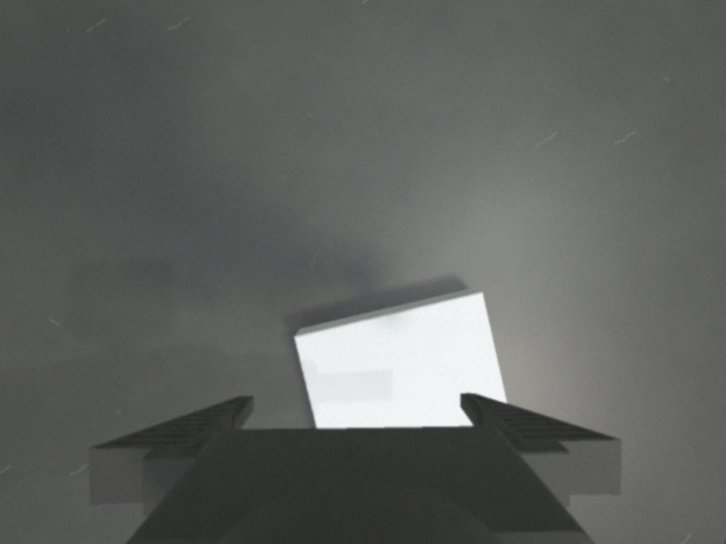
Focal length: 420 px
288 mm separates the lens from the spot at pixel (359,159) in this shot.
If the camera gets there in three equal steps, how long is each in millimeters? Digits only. 96
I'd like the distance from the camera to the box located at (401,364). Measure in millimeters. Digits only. 264
